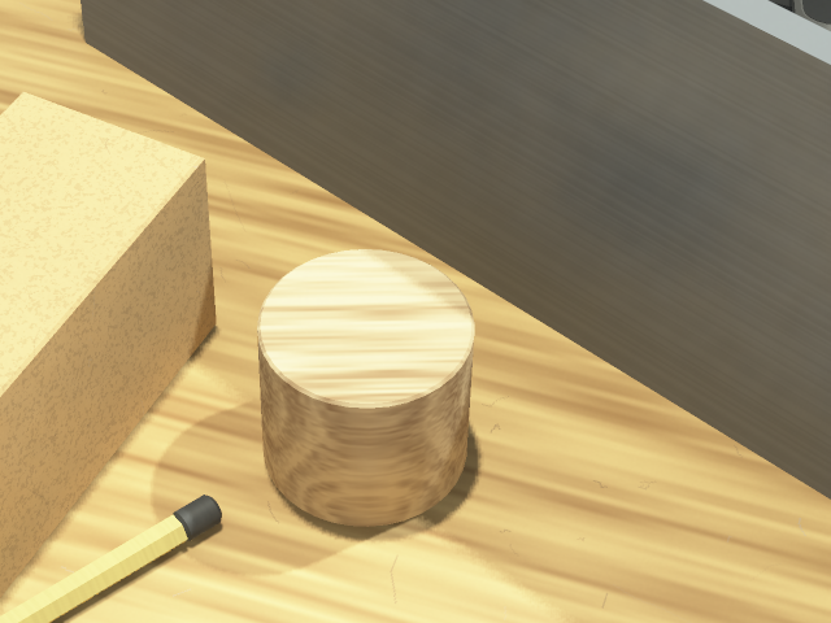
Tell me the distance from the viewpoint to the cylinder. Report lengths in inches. 17.8 inches.
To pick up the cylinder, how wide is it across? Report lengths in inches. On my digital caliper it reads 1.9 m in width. Roughly 1.9 inches. The 1.9 m figure must have the wrong number or unit.
